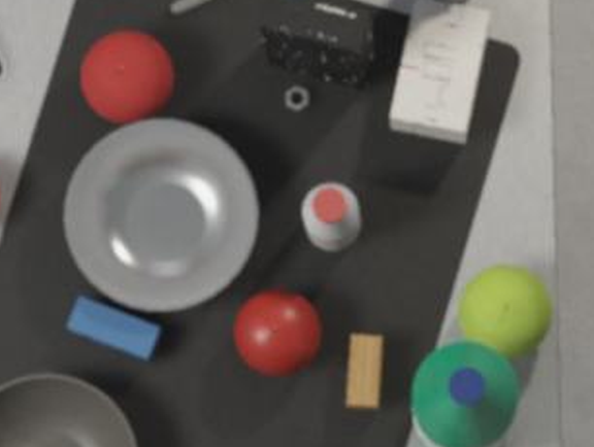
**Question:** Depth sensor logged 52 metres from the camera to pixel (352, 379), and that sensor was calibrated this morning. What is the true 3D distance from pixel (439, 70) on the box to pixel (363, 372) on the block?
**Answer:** approximately 0.27 metres

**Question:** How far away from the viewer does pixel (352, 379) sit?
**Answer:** 52 metres can't be right. It looks like about 2.93 metres.

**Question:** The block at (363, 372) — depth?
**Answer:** approximately 2.93 metres

